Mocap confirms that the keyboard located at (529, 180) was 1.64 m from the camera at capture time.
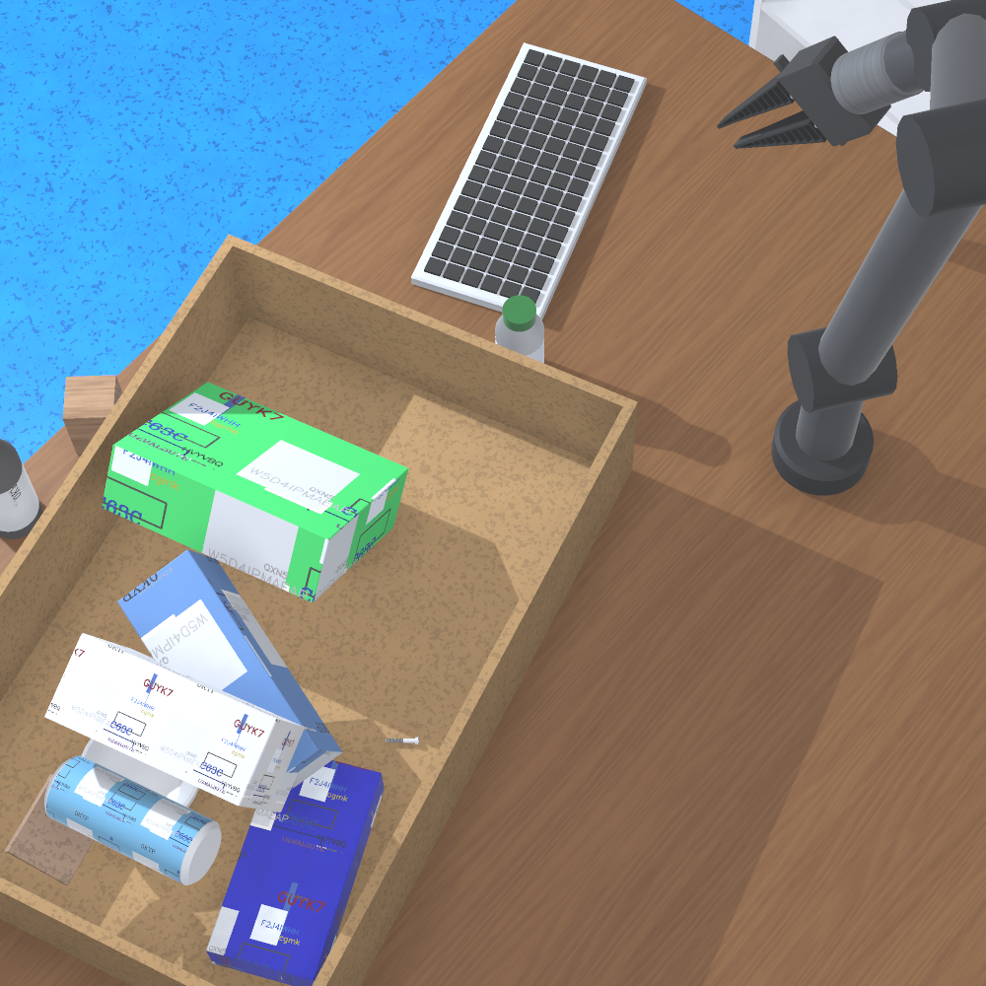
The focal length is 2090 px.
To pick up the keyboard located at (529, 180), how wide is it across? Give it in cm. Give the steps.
Distance from the camera = 164.0 cm (your figure)
Endpoints: (470, 155), (591, 208)
Apparent size = sqrt((591 - 470)**2 + (208 - 155)**2) = 132 px
True size = distance from the camera * apparent size / focal length = 164.0 * 132 / 2090 = 10.4 cm
